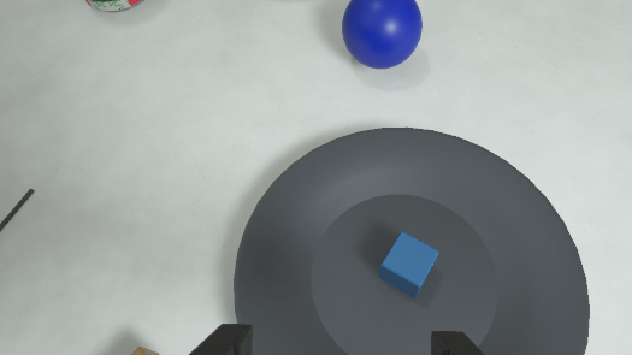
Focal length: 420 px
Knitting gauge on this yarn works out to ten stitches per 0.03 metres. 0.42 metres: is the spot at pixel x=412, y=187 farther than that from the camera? no
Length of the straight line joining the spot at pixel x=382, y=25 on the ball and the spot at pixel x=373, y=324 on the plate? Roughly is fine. Around 0.21 metres, point to point.
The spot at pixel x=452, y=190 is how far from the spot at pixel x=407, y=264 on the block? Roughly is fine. Looks like 0.07 metres.
